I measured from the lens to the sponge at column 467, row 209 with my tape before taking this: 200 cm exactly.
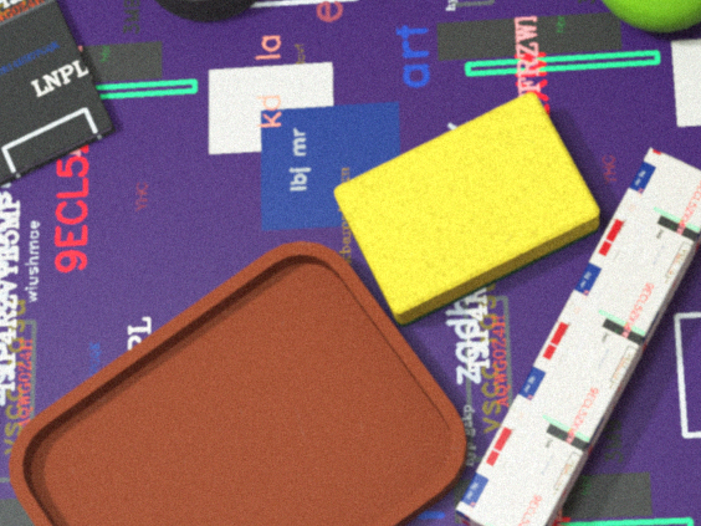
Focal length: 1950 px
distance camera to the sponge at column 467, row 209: 200 cm
